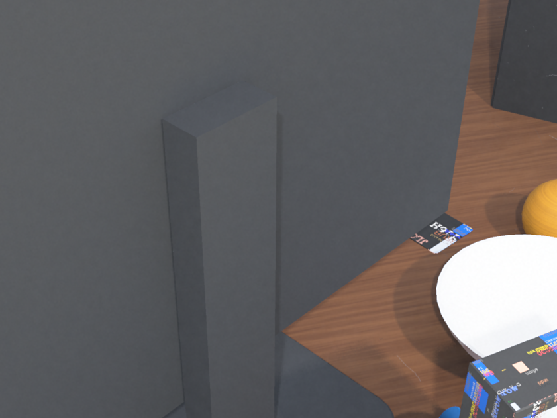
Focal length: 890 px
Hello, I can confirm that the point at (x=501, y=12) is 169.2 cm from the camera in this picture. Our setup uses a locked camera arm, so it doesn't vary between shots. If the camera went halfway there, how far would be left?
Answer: 84.6 cm
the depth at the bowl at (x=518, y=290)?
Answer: 103.8 cm
